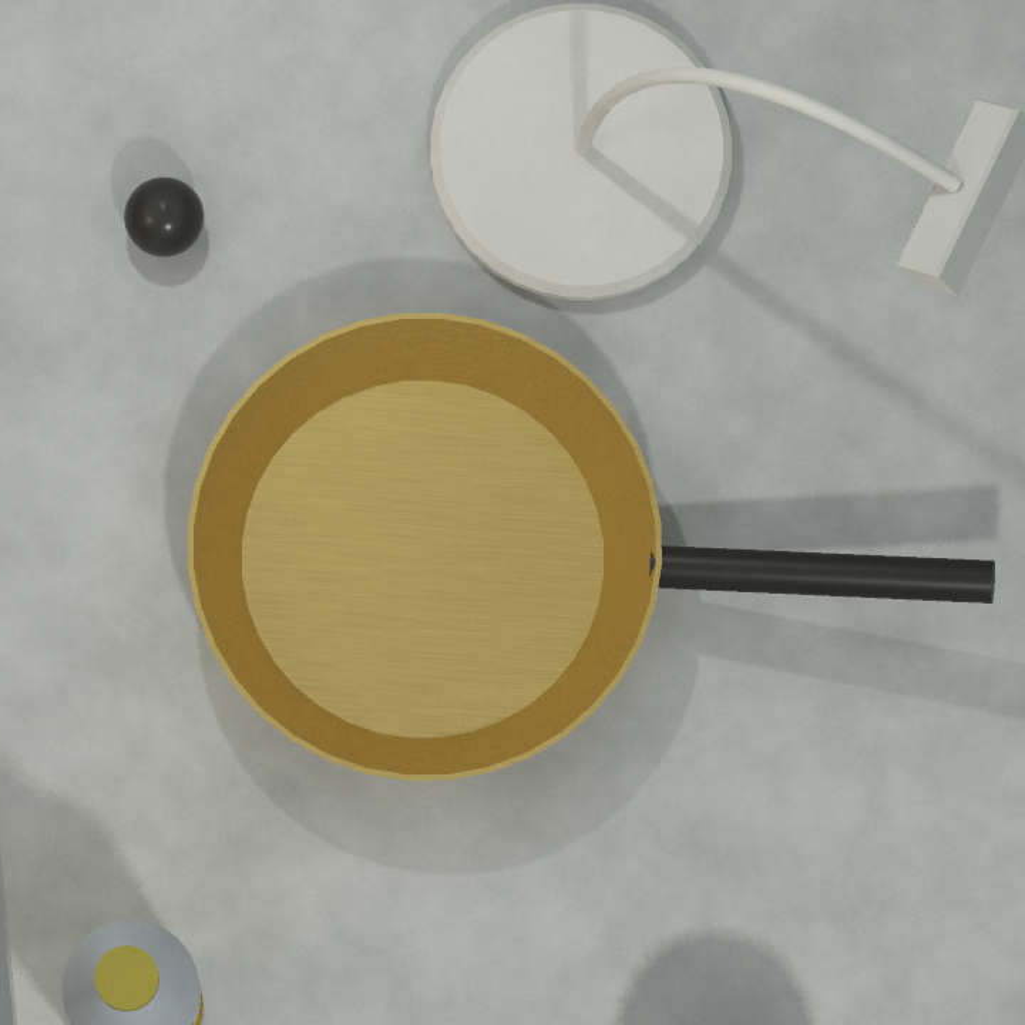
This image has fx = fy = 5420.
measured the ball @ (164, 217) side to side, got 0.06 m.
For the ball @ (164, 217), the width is 0.06 m.
